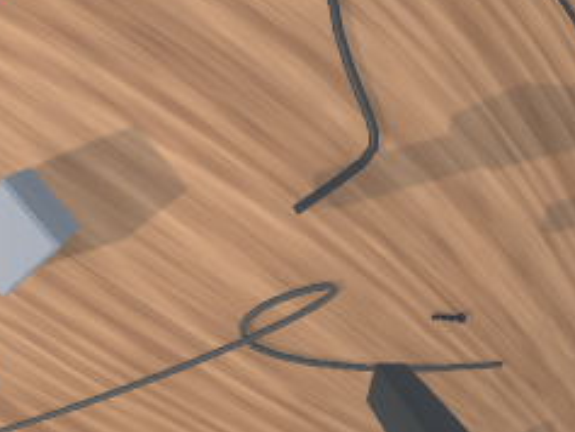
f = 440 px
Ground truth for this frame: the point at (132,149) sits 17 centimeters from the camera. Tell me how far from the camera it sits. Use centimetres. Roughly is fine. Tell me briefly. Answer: 17 centimeters, as you mentioned.
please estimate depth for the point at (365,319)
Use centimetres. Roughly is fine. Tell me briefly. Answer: Depth: 21 centimeters.
